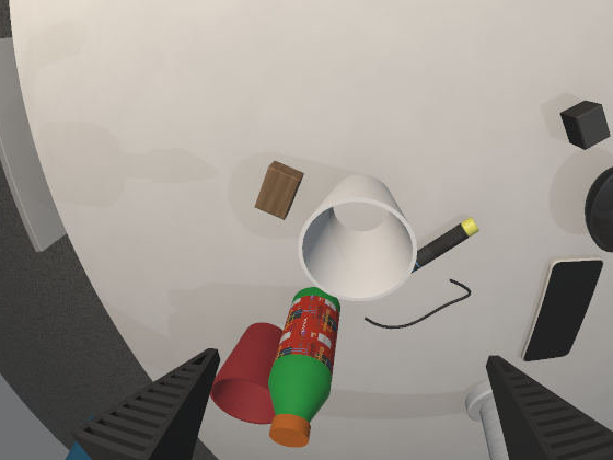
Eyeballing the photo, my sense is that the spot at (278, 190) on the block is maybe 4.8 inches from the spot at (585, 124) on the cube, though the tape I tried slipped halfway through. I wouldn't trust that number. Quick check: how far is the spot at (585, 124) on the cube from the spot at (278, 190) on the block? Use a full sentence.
As the crow flies, the spot at (585, 124) on the cube to the spot at (278, 190) on the block is 10.7 inches.

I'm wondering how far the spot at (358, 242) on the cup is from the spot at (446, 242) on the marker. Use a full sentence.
Going straight from the spot at (446, 242) on the marker to the spot at (358, 242) on the cup covers 3.2 inches.

